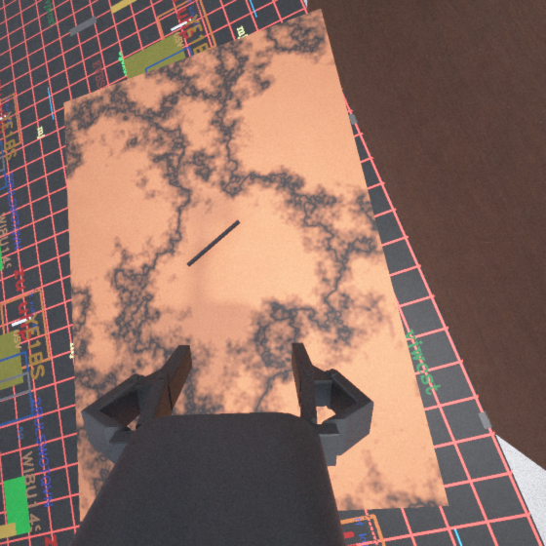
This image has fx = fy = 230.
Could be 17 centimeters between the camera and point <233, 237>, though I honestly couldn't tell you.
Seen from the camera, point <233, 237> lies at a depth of 28.7 centimeters.
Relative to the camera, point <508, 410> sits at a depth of 65.4 centimeters.
